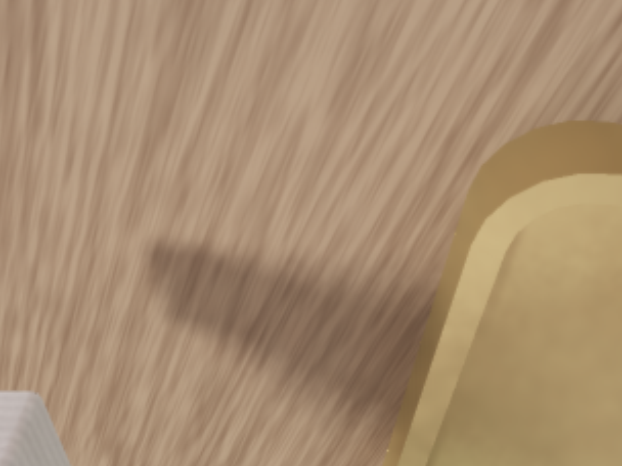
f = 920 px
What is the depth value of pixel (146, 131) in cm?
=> 13.6 cm
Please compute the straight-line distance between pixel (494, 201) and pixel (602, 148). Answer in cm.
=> 1.6 cm
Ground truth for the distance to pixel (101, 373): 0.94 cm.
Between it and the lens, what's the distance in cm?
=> It looks closer to 17.5 cm, so I'd double-check that 0.94 cm.
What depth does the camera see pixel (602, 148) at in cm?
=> 12.3 cm
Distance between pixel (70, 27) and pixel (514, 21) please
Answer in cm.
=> 5.8 cm
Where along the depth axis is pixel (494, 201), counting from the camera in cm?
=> 12.6 cm
